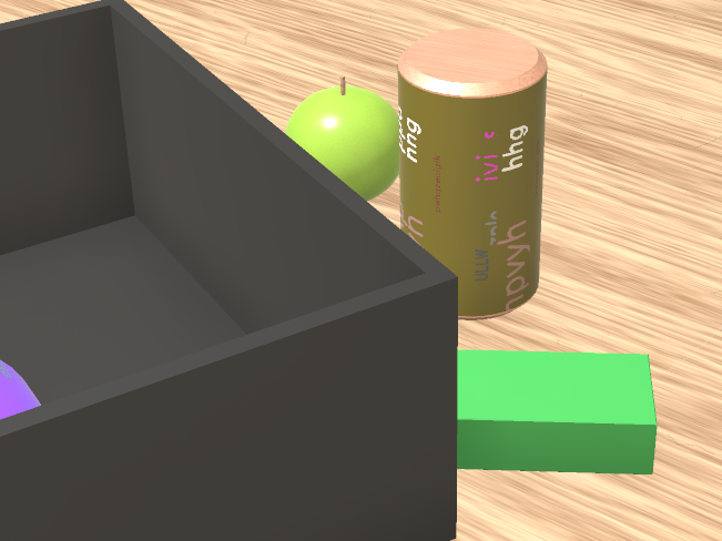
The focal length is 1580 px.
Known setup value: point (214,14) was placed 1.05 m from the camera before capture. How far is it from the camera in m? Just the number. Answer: 1.05
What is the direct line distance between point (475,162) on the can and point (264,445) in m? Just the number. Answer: 0.2
